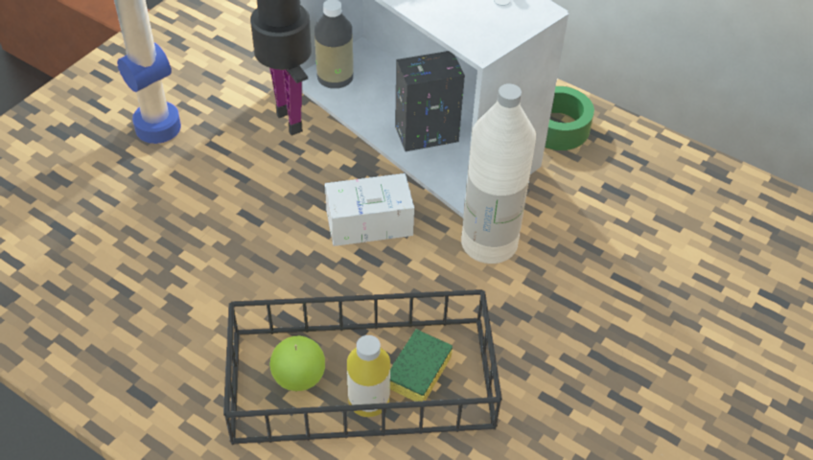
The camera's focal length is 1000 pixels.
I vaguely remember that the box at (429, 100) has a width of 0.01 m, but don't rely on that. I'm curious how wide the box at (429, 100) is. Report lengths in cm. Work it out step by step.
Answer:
Depth ~ 161.1 cm
Endpoints: (395, 101), (461, 101)
Apparent size = 461 - 395 = 66 px
Real size = depth * apparent size / focal length = 161.1 * 66 / 1000 = 10.6 cm
